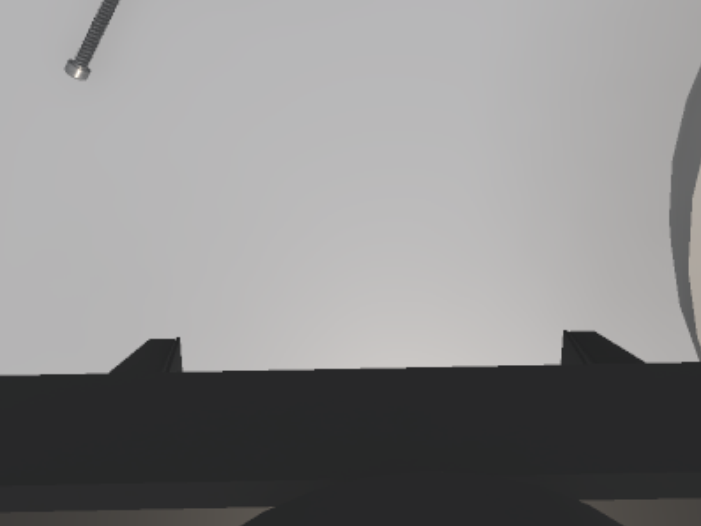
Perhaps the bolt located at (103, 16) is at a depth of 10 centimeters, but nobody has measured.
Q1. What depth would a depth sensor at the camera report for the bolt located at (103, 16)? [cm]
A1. ~16 centimeters

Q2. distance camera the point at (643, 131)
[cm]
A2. ~17 centimeters

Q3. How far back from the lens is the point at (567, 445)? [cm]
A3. ~10 centimeters

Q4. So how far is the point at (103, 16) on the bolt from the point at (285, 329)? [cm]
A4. ~7 centimeters

